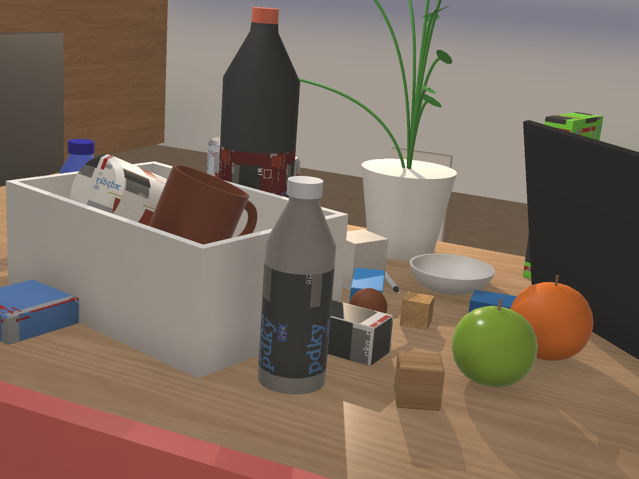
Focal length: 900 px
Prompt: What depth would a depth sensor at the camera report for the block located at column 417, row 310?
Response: 0.942 metres

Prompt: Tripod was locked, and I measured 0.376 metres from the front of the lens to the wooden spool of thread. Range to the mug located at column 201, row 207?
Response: 0.835 metres

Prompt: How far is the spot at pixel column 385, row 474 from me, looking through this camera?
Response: 0.659 metres

